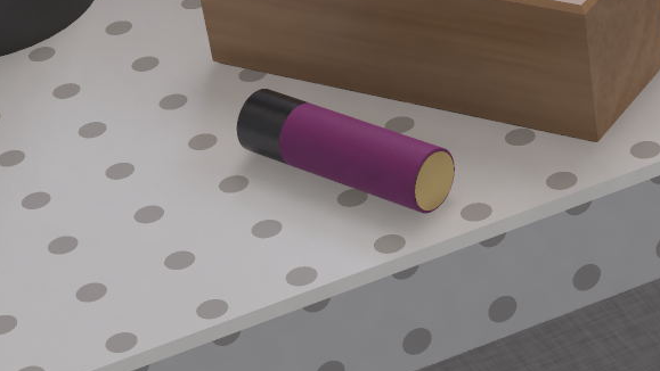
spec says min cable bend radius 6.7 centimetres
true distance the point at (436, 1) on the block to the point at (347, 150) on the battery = 3.9 centimetres.
